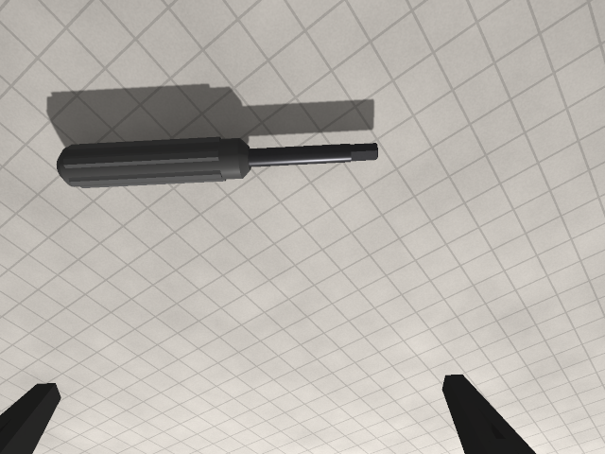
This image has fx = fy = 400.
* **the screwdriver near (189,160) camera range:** 14.3 centimetres.
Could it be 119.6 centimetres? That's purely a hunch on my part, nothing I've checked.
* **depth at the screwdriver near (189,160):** 14.3 centimetres.
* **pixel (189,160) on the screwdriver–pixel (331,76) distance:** 5.9 centimetres.
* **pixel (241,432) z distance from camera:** 27.3 centimetres.
